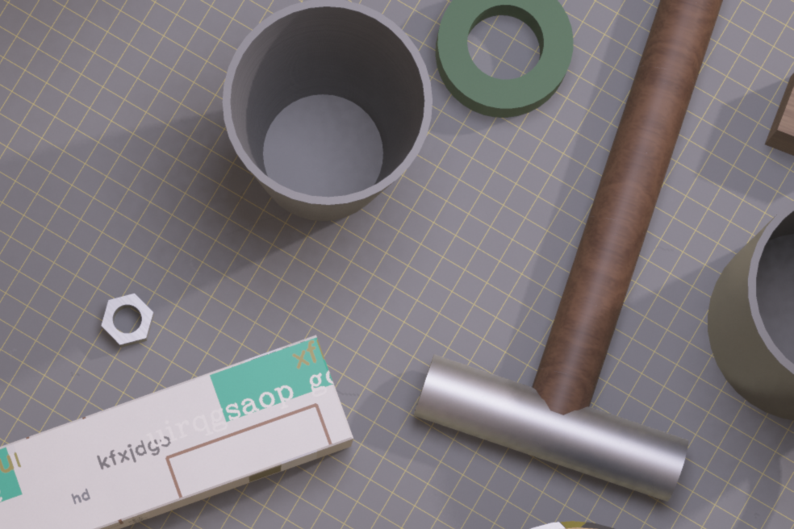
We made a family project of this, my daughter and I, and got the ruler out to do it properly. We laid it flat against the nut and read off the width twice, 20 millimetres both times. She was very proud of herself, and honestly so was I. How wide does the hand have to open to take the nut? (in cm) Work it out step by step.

Actual size = 2.0 cm, as given
Answer: 2.0 cm
